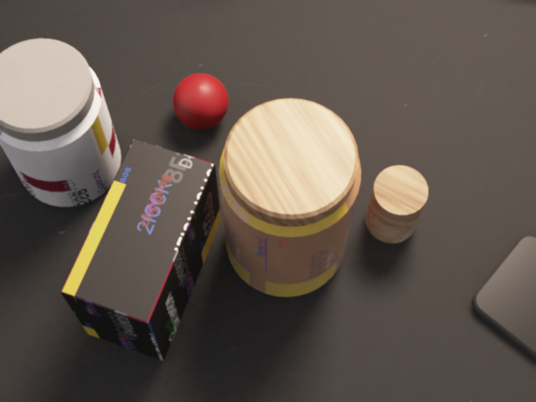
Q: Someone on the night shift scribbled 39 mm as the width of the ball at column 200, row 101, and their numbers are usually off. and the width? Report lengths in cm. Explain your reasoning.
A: Depth ≈ 62.9 cm
Opposite edges: (173, 101), (228, 101)
Apparent size = 228 - 173 = 55 px
Focal length ≈ 890 px
Real size = depth · apparent size / focal length = 62.9 · 55 / 890 = 3.9 cm
